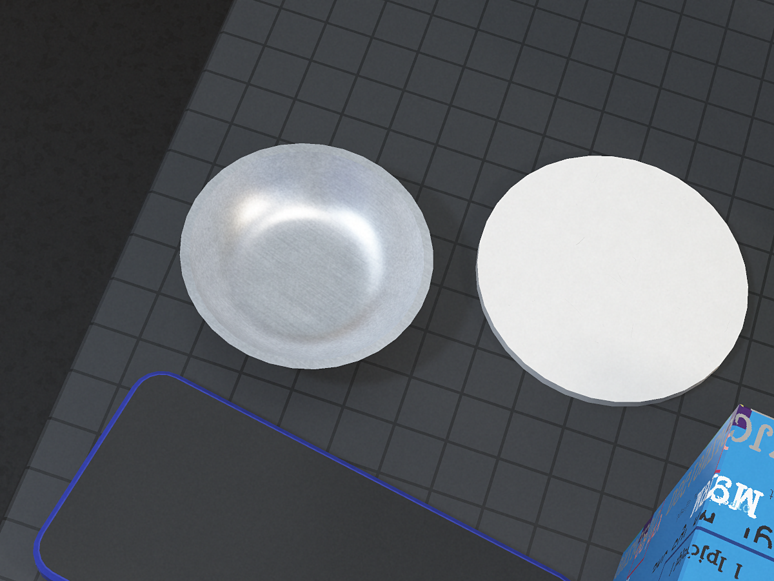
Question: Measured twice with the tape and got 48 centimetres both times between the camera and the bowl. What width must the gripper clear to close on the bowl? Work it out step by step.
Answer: Distance = 48.0 cm (as stated)
Endpoints: (180, 256), (432, 256)
Size in the image = 432 - 180 = 252 px
Focal length ≈ 1630 px
Real size = distance * size in the image / focal length = 48.0 * 252 / 1630 = 7.4 cm
